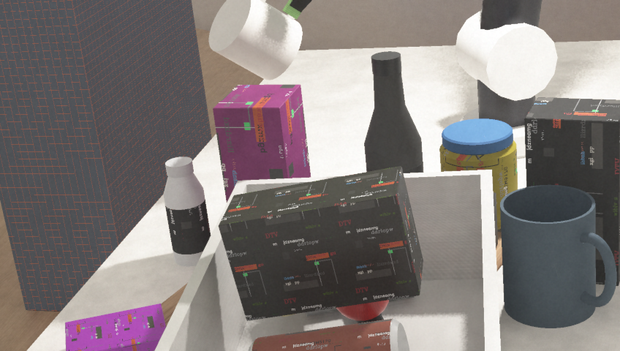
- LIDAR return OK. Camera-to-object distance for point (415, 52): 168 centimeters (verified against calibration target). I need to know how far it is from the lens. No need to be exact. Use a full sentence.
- Point (415, 52) is at a depth of 168 centimeters.
